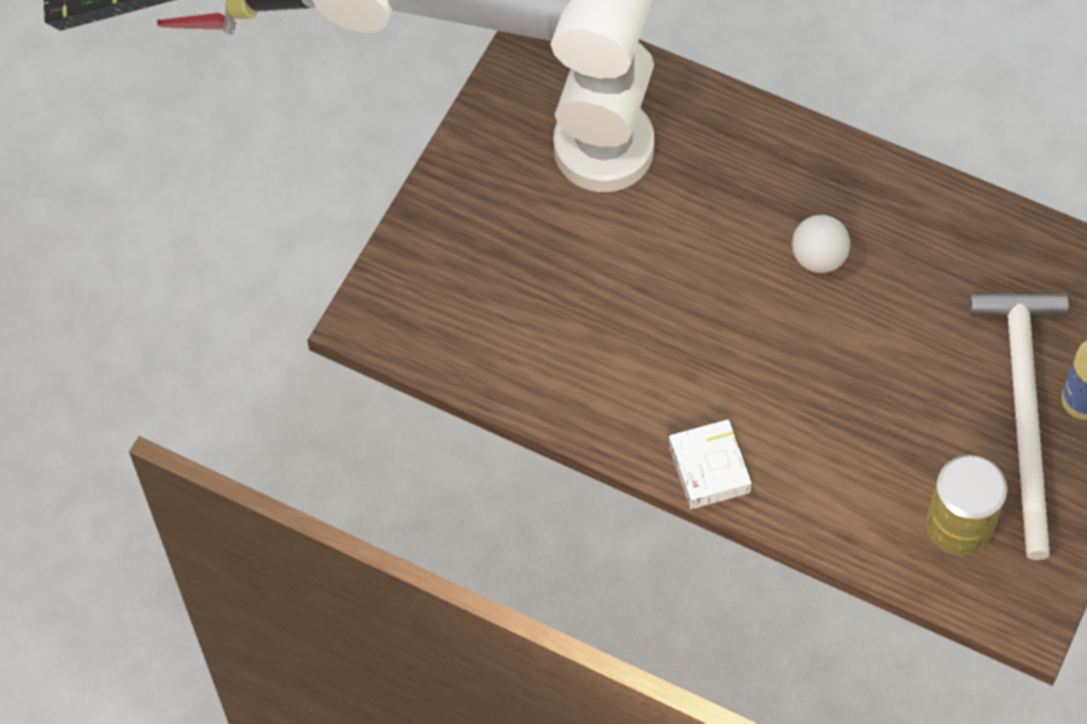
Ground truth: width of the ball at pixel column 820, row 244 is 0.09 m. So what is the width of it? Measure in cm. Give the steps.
Actual span = 9.0 cm (from the question)
So the width is 9.0 cm.
